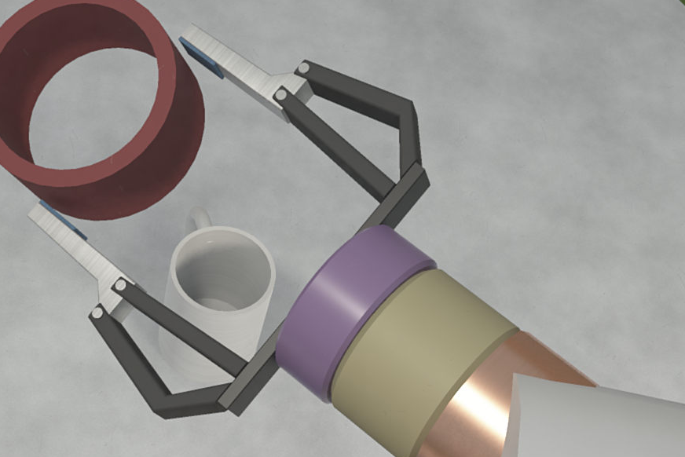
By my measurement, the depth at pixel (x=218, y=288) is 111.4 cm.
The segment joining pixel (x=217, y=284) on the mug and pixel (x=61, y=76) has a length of 24.1 cm.
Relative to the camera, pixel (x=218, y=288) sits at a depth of 111.4 cm.
